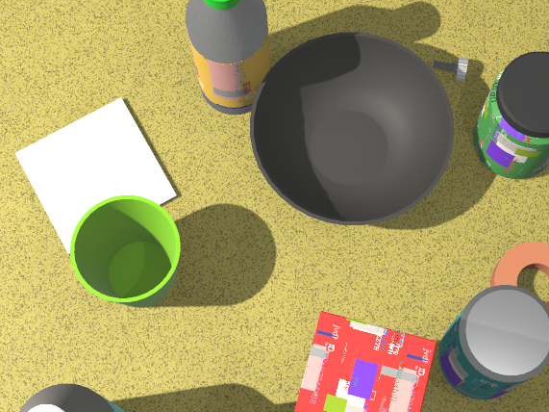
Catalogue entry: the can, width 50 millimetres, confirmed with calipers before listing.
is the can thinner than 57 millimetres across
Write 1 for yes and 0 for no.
1

